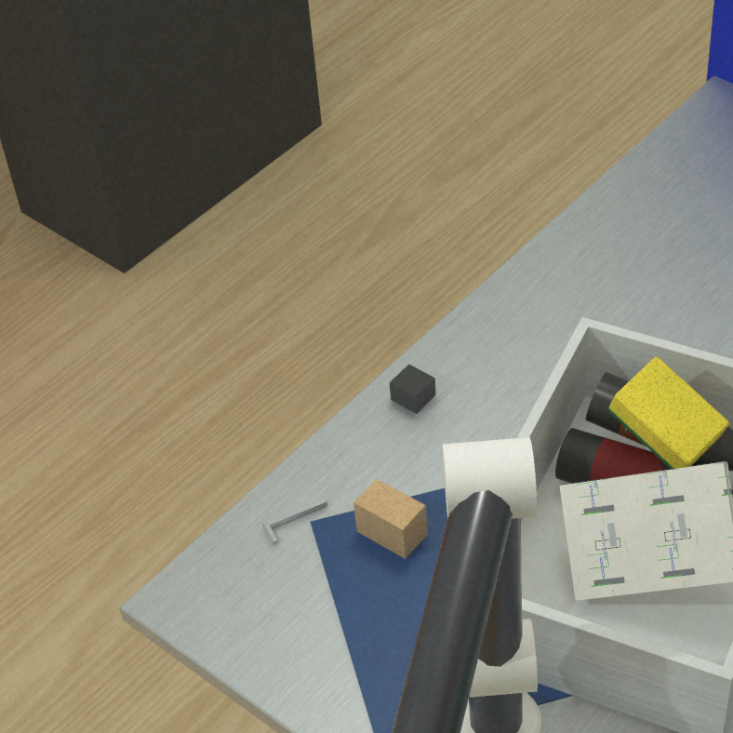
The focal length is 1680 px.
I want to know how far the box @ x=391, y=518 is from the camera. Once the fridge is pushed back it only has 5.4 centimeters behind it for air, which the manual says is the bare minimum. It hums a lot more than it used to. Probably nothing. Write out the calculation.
Actual span ≈ 8.3 cm
Endpoints: (357, 499), (424, 537)
Apparent span = √((424 − 357)² + (537 − 499)²) = 77 px
Distance = focal length × actual span / apparent span = 1680 × 8.3 / 77 = 181.1 cm
